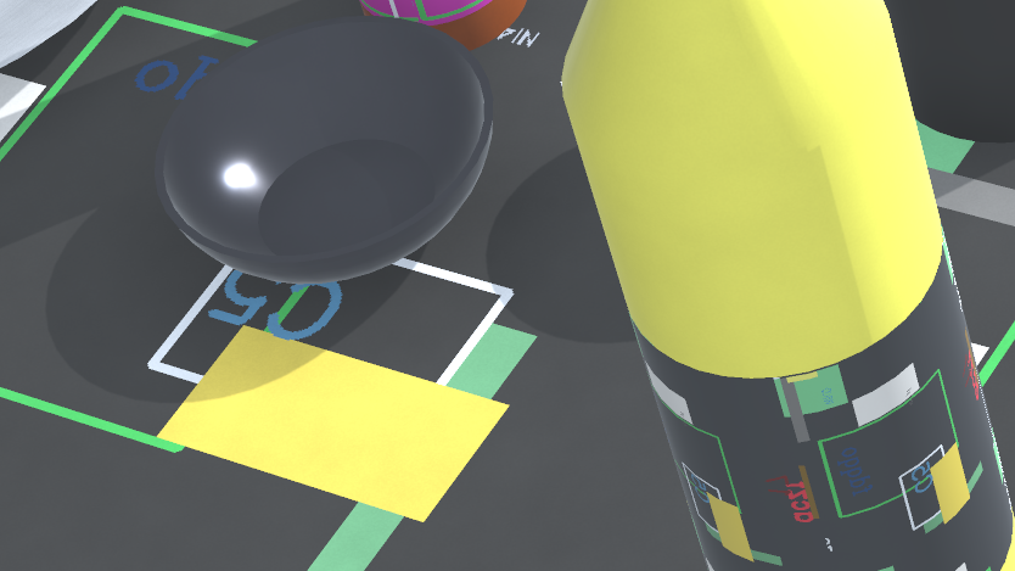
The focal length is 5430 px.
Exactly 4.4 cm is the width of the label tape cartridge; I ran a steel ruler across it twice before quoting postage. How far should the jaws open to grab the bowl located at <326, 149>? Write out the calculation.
Depth ≈ 174.5 cm
Edges: (169, 214), (489, 86)
Span in the image = √((489 - 169)² + (214 - 86)²) = 345 px
True span = depth × span in the image / focal length = 174.5 × 345 / 5430 = 11.1 cm
